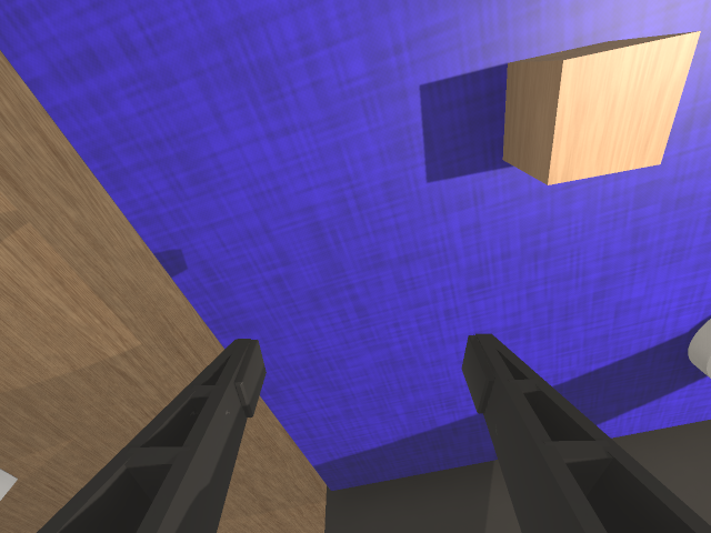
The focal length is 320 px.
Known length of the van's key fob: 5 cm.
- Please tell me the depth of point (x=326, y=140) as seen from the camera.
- Maybe 18.2 cm.
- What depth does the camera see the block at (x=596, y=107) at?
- Roughly 13.2 cm.
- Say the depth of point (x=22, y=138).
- 91.8 cm or so.
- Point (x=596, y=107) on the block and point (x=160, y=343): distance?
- Looks like 156.5 cm.
